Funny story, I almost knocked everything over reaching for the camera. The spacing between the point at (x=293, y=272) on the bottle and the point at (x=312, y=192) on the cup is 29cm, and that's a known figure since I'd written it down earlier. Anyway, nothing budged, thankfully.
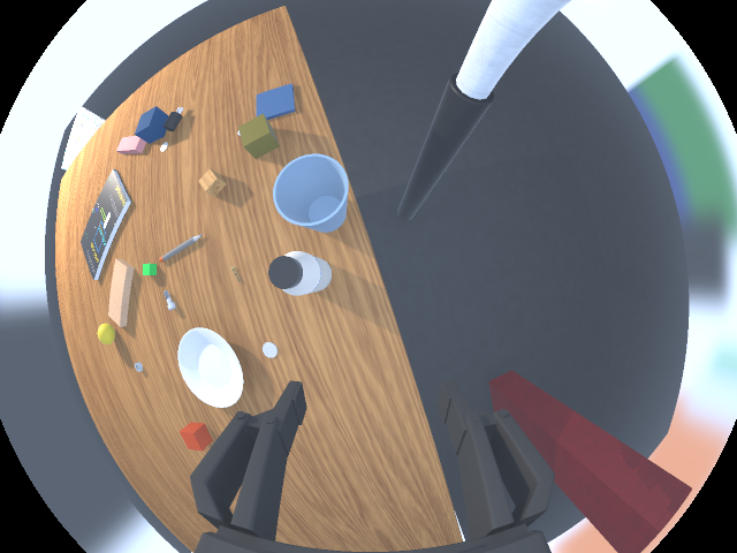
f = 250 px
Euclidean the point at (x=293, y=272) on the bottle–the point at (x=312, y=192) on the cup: 29cm.
